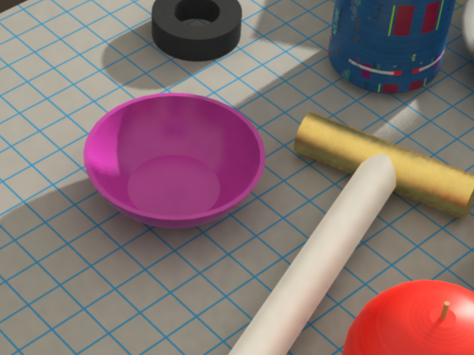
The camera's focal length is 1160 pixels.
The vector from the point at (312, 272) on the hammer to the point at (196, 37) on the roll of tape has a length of 0.218 m.
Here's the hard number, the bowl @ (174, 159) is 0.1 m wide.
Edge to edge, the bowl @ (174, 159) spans 0.1 m.
